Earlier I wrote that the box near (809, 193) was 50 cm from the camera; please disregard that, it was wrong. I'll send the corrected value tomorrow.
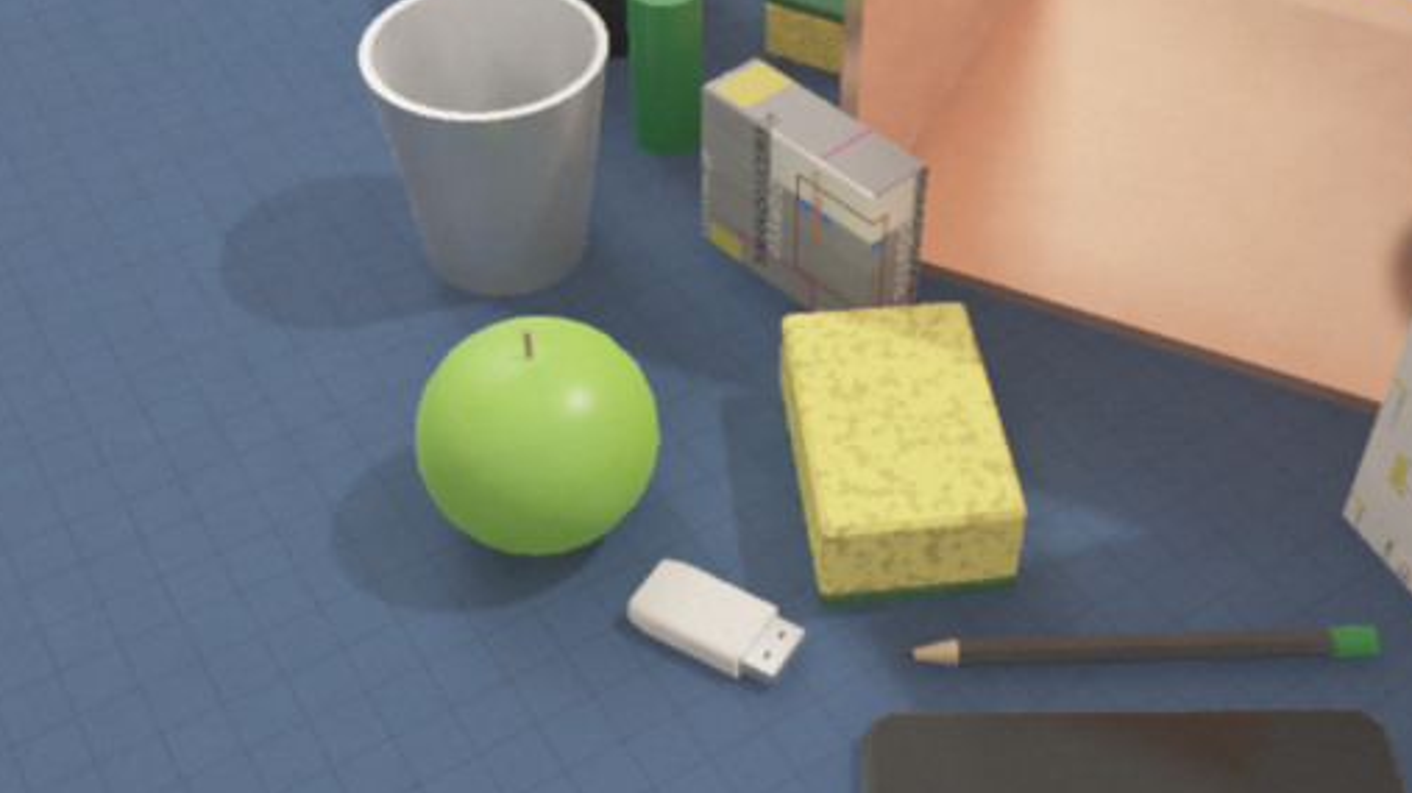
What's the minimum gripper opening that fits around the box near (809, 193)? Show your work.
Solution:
Depth ≈ 61.4 cm
Edges: (703, 134), (918, 268)
Apparent span = √((918 - 703)² + (268 - 134)²) = 253 px
Focal length ≈ 1760 px
Real span = depth · apparent span / focal length = 61.4 · 253 / 1760 = 8.8 cm
